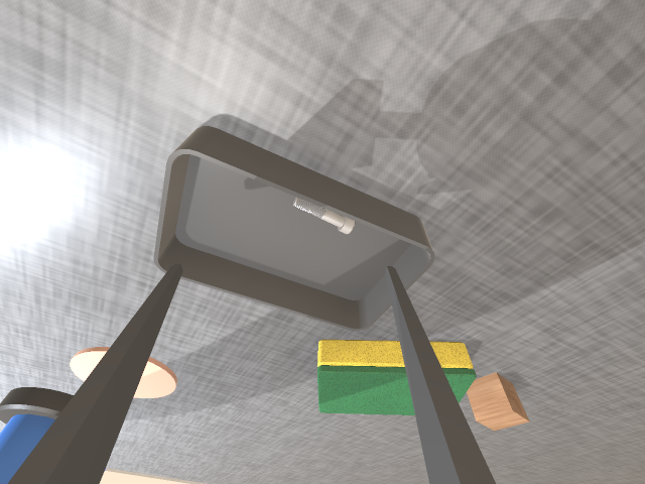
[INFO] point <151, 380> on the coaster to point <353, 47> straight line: 319mm
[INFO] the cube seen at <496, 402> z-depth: 251mm
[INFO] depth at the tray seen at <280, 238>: 169mm
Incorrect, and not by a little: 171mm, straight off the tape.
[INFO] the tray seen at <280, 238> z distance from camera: 171mm
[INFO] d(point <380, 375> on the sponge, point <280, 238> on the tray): 129mm
